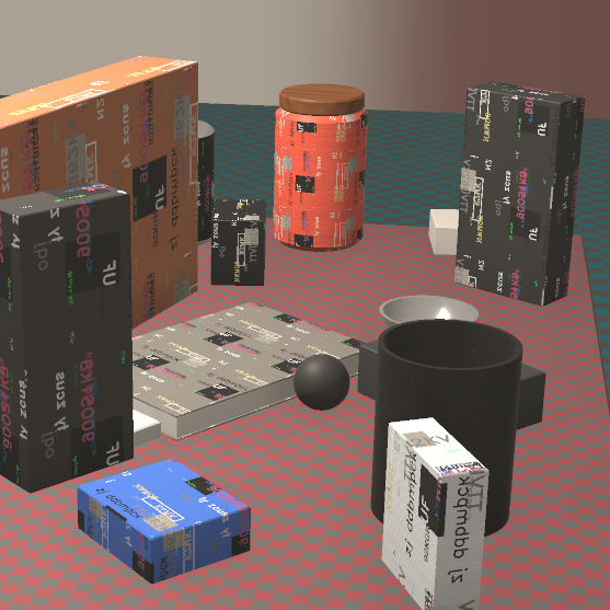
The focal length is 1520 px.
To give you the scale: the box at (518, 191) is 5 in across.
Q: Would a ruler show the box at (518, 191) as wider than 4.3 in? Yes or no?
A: Yes
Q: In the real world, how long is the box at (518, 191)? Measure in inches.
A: 9.1
